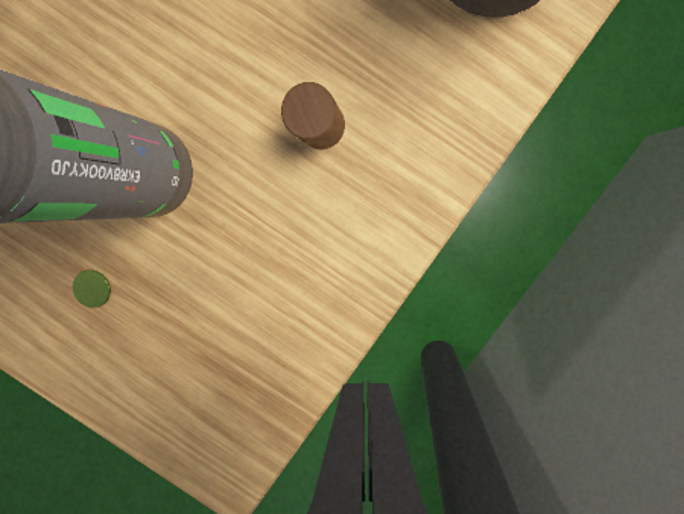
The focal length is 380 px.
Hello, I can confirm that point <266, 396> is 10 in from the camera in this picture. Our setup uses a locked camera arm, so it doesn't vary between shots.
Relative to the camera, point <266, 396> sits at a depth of 10 in.
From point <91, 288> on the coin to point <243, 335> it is 4 in.
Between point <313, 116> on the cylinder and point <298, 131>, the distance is 0.4 in.
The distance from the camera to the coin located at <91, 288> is 10.2 in.
